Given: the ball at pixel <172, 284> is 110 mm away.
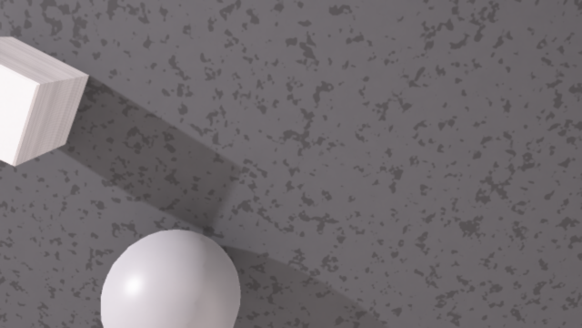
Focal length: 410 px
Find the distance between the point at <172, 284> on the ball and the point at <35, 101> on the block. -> 60 mm
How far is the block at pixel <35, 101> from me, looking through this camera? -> 107 mm
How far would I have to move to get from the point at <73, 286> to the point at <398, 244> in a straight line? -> 122 mm
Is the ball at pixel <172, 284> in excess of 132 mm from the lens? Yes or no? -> No
